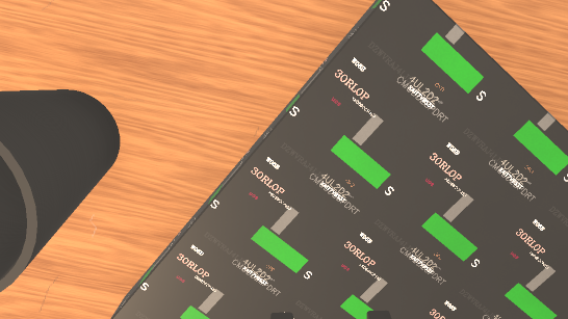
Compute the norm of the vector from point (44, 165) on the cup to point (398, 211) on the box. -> 0.145 meters
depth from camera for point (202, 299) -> 0.219 meters
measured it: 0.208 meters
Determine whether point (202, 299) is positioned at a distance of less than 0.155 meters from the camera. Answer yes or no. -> no
